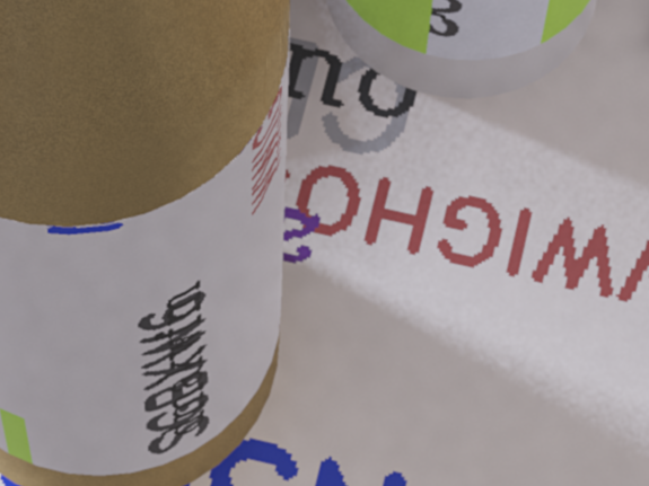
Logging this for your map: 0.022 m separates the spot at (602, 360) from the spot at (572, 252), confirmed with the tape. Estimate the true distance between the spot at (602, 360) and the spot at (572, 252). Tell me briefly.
No need to estimate: it's 0.022 m.
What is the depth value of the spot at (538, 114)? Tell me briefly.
The camera is 0.523 m from the spot at (538, 114).
